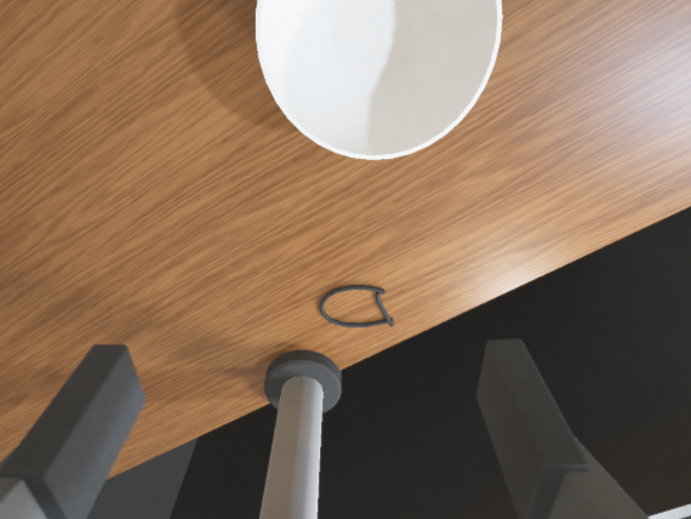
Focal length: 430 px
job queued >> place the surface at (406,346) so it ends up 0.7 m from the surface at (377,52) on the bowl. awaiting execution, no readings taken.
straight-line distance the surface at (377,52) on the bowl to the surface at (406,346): 0.599 m
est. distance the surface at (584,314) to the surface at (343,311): 0.419 m
